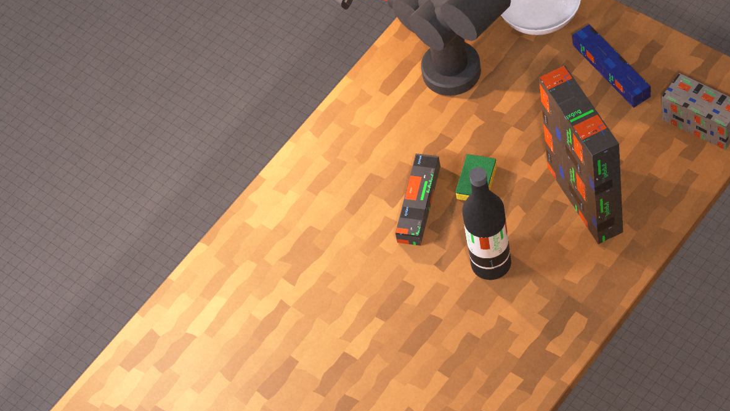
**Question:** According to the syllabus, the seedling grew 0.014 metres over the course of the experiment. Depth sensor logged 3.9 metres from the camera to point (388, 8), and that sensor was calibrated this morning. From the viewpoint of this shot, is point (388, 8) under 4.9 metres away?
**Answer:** yes

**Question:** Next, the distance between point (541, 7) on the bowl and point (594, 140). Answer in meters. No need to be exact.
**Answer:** 0.5

